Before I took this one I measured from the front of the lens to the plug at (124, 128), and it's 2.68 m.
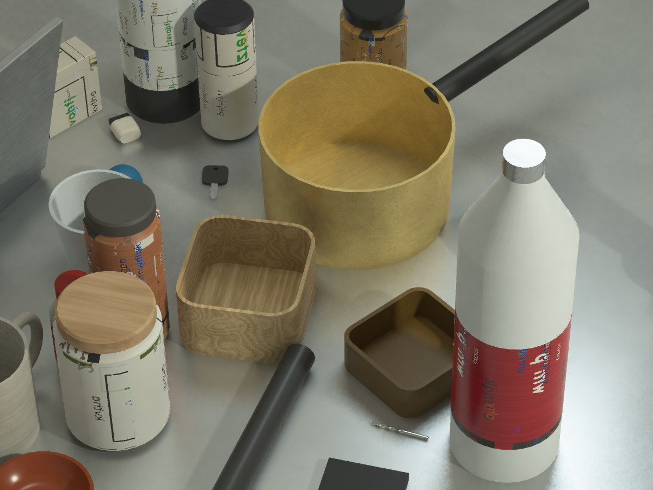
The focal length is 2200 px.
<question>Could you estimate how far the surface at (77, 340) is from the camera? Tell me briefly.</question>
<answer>Depth: 2.23 m.</answer>
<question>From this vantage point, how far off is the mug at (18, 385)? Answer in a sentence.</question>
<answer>The camera is 2.27 m from the mug at (18, 385).</answer>
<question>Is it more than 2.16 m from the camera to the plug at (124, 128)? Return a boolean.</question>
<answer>True</answer>
